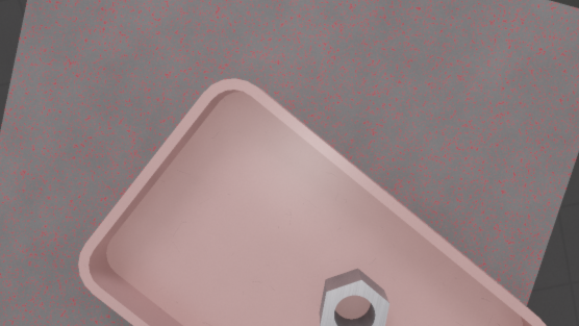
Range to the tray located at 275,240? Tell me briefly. It's roughly 23.5 centimetres from the lens.
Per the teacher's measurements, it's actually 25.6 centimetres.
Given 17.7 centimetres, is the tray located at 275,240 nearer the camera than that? no
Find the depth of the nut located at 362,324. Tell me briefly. The camera is 24.9 centimetres from the nut located at 362,324.
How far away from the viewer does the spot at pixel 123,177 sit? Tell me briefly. It's 26 centimetres away.
